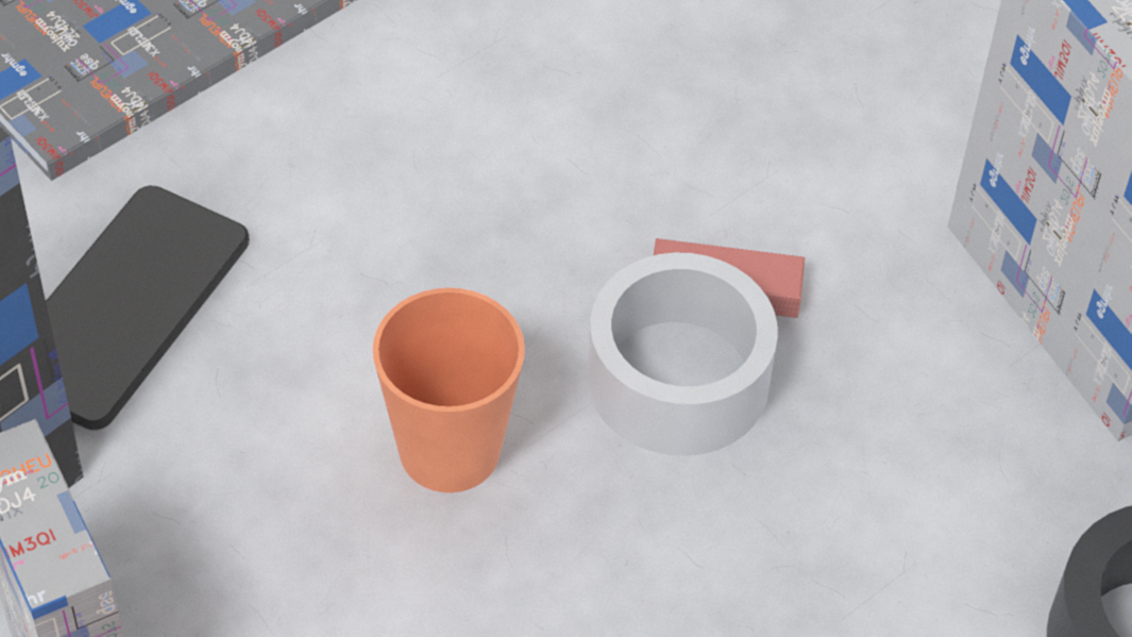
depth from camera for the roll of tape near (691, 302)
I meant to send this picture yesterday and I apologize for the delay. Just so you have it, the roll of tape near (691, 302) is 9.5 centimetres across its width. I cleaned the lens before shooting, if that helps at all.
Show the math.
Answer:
True span ≈ 9.5 cm (as stated)
Endpoints: (589, 339), (772, 369)
Span in the image = √((772 - 589)² + (369 - 339)²) = 185 px
Focal length ≈ 2550 px
Distance from the camera = focal length × true span / span in the image = 2550 × 9.5 / 185 = 130.9 cm
